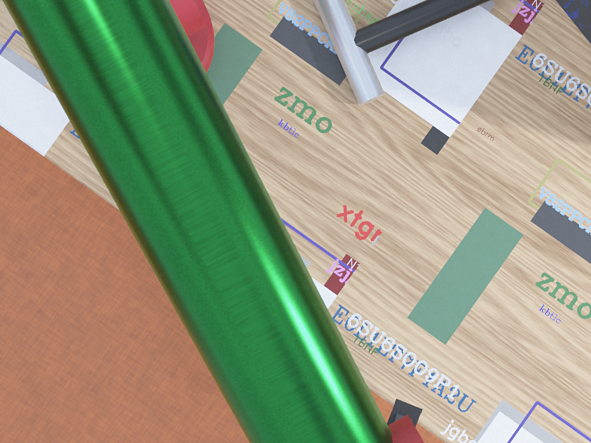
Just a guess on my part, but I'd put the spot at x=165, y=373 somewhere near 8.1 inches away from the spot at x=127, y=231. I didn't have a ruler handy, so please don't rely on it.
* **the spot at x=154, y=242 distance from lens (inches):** 24.2
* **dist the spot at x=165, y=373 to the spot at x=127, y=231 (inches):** 9.9
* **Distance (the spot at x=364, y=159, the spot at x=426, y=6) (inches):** 6.2
